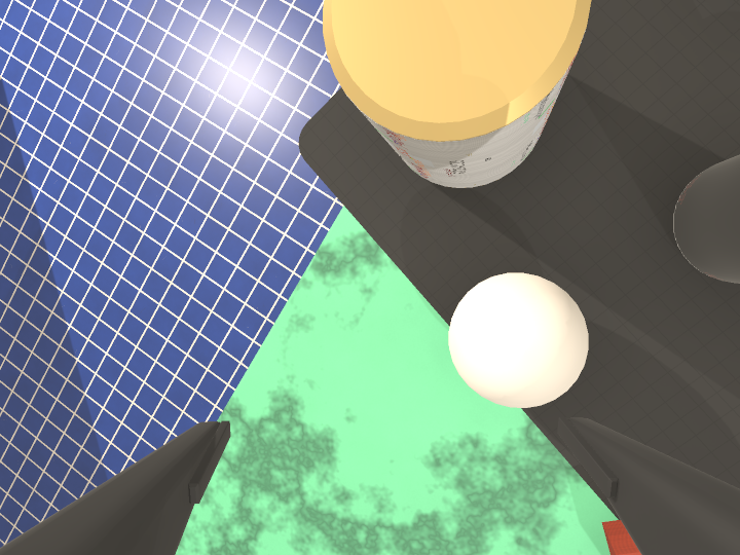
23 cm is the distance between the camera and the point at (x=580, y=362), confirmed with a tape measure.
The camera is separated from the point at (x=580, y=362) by 23 cm.
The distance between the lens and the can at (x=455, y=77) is 16.2 cm.
